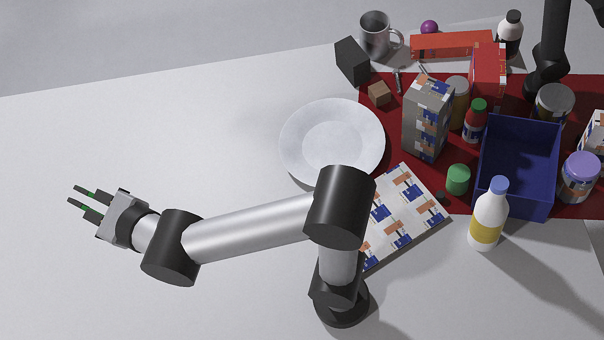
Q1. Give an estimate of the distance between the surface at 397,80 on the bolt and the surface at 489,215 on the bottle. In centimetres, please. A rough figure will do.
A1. 46 cm

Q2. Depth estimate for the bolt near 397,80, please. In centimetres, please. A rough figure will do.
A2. 147 cm

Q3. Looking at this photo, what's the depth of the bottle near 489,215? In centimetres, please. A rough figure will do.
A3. 113 cm

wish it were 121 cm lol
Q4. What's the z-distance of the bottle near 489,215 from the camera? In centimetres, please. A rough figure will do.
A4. 113 cm

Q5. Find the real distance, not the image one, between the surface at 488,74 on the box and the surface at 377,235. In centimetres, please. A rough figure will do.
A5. 39 cm

